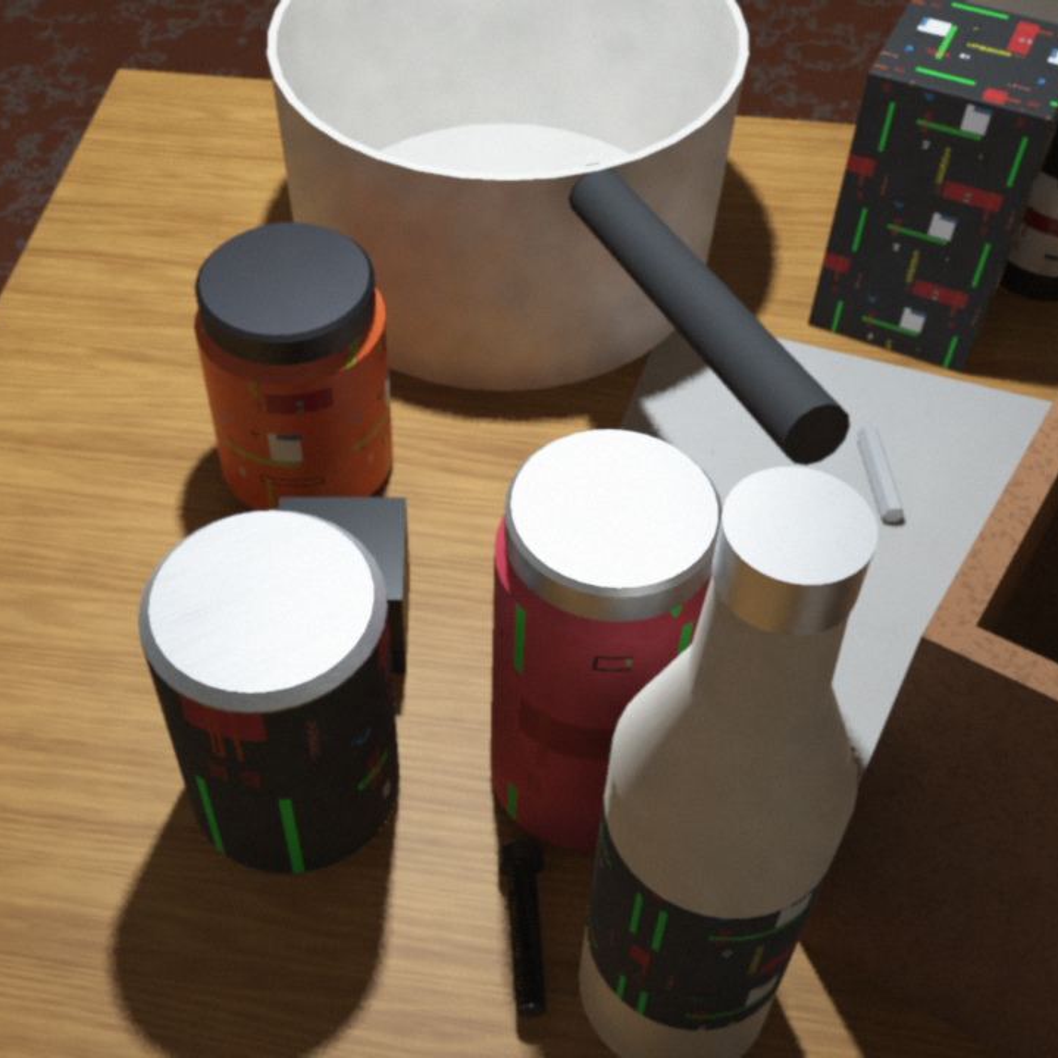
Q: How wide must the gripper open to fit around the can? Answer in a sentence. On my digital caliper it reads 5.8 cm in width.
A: I'll go with the given 5.8 cm.
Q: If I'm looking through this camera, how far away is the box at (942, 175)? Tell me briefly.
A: 46.8 cm from the camera.
